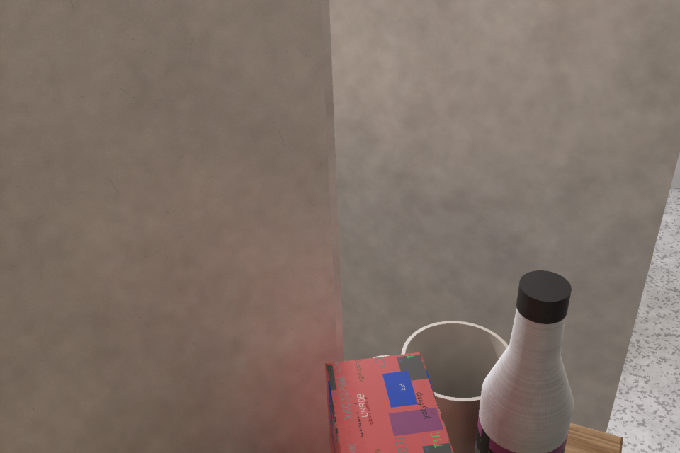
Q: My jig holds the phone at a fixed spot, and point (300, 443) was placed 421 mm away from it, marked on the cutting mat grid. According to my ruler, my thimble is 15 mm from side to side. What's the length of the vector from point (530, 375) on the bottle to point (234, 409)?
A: About 156 mm.
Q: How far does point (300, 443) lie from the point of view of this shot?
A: 421 mm.
